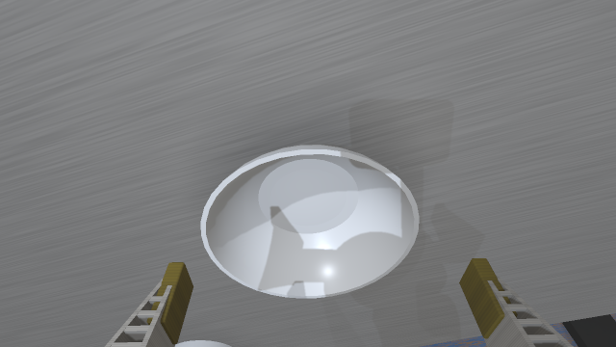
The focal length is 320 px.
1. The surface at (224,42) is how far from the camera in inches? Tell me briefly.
It's roughly 6.4 inches from the lens.
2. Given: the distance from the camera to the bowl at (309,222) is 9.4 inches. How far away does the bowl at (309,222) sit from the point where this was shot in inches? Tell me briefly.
That's 9.4 inches.
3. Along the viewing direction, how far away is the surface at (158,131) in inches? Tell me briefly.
The camera is 7.6 inches from the surface at (158,131).
